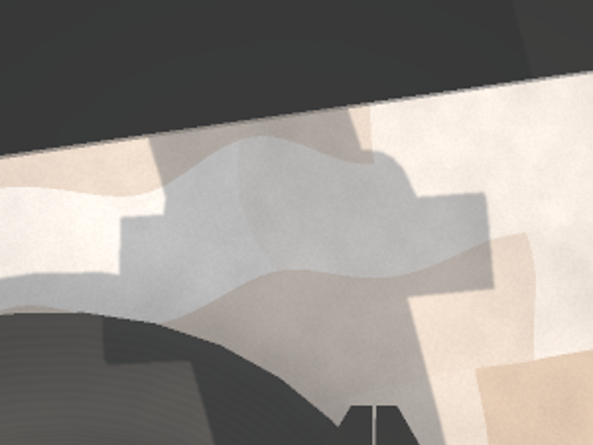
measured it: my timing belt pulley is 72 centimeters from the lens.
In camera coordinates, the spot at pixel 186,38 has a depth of 98.2 centimeters.
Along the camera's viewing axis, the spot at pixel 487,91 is 17.5 centimeters out.
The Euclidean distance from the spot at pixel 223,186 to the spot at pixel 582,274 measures 12.1 centimeters.
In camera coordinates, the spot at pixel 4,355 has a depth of 14.4 centimeters.
